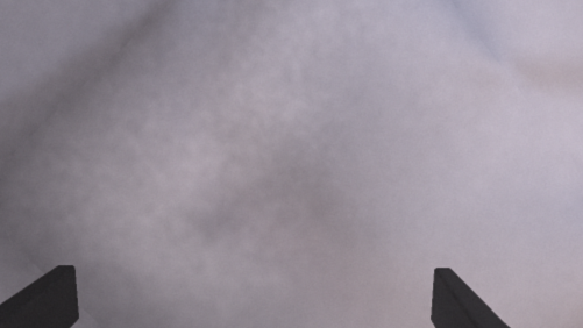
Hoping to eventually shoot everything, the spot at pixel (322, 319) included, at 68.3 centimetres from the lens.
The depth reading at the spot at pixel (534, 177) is 13.9 centimetres.
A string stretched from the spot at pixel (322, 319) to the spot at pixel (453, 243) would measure 5.5 centimetres.
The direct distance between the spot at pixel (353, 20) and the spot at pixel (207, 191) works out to 7.6 centimetres.
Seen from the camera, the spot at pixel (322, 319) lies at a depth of 15.2 centimetres.
